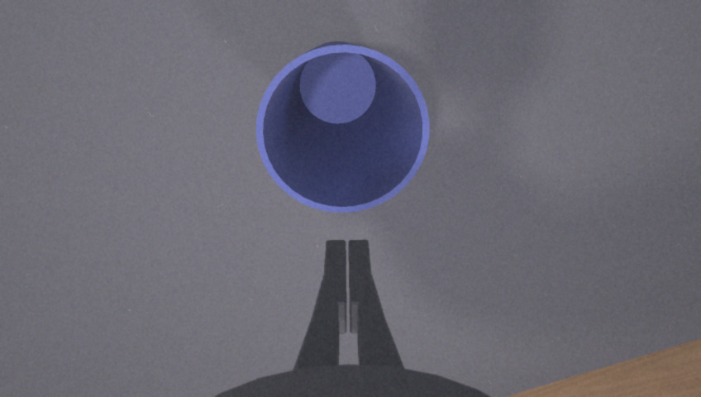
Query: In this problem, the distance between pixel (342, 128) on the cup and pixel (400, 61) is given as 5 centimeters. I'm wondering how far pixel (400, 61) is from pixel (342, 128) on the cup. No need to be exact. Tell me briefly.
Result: Straight-line distance, pixel (342, 128) on the cup to pixel (400, 61): 5 centimeters.
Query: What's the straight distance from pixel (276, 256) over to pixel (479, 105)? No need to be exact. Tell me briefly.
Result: The 3D distance between pixel (276, 256) and pixel (479, 105) comes to 16 centimeters.
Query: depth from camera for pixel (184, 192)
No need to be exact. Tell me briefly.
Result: Measured from the camera, pixel (184, 192) is 31 centimeters away.
